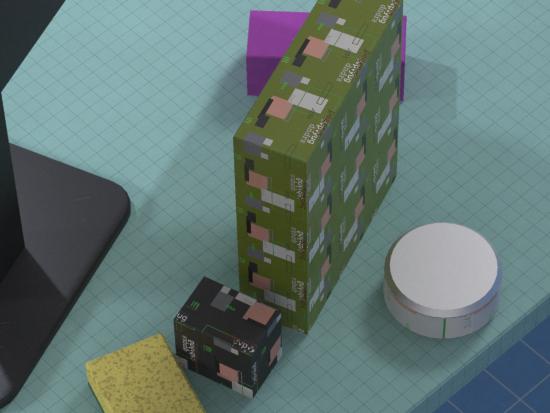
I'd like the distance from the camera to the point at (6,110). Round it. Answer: Around 2 m.
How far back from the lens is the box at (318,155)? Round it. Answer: Around 1.7 m.
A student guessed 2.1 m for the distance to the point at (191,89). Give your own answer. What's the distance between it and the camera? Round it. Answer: Around 2 m.
